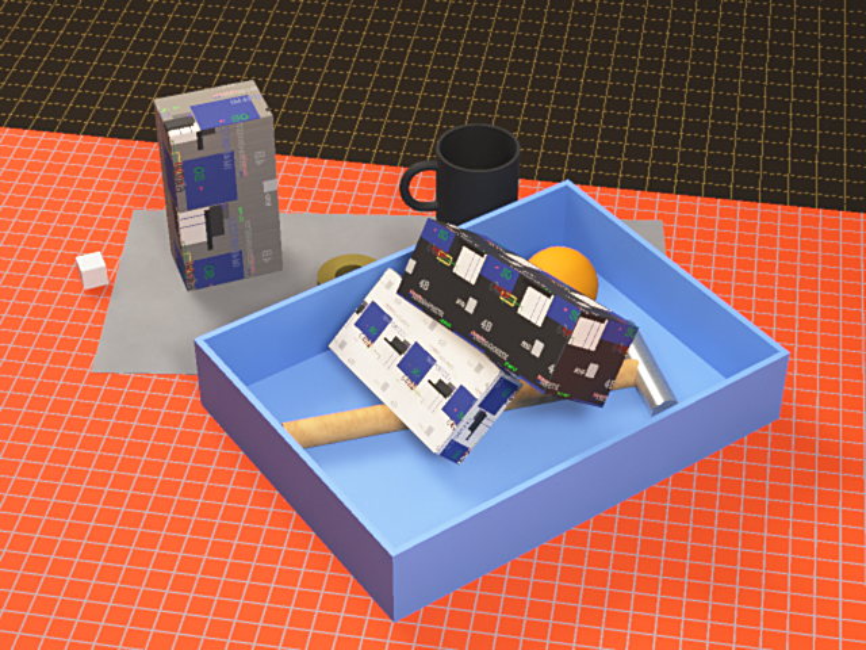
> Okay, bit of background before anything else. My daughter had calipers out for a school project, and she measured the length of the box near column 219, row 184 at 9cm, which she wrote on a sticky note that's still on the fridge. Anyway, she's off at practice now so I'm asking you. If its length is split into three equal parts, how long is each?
3cm
